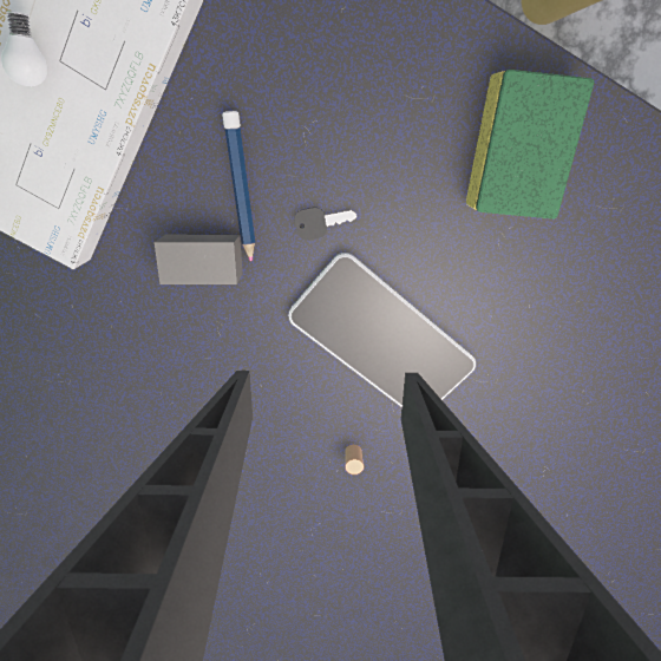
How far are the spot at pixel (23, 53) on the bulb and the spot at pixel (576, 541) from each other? Approximately 61.2 cm.
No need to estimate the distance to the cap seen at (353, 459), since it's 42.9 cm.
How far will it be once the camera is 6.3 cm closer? 36.6 cm.
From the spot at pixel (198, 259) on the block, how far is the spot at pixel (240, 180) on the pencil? Approximately 6.4 cm.
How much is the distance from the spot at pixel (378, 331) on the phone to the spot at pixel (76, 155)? Approximately 24.9 cm.
